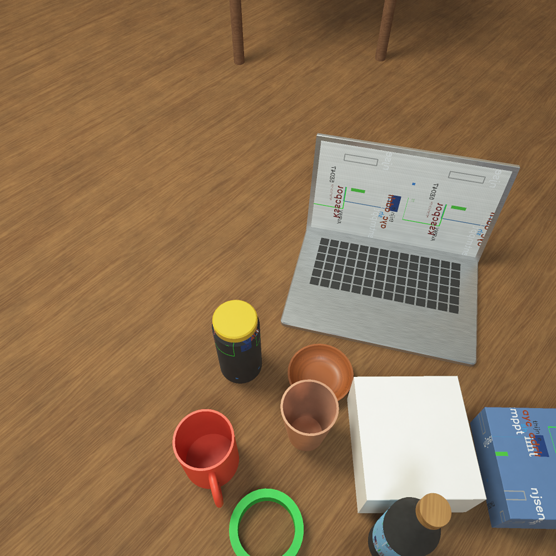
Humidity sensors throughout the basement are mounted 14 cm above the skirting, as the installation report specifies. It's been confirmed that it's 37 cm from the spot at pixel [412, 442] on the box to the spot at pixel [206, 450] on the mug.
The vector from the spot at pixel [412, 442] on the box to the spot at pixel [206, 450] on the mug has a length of 37 cm.
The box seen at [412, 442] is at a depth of 81.9 cm.
